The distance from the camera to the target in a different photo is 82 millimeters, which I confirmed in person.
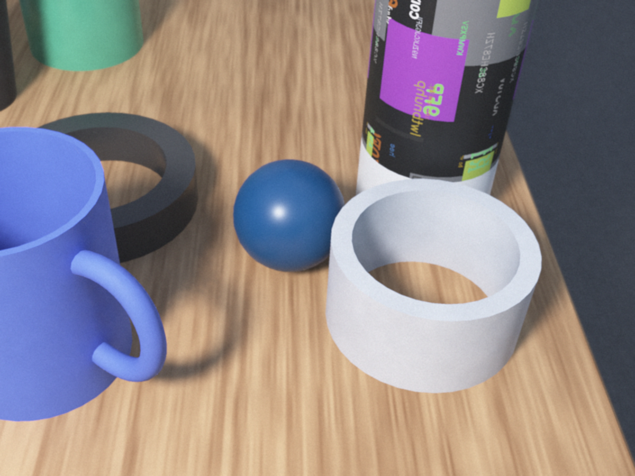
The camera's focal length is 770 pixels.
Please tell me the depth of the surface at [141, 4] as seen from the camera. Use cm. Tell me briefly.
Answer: Seen from the camera, the surface at [141, 4] lies at a depth of 61.8 centimetres.
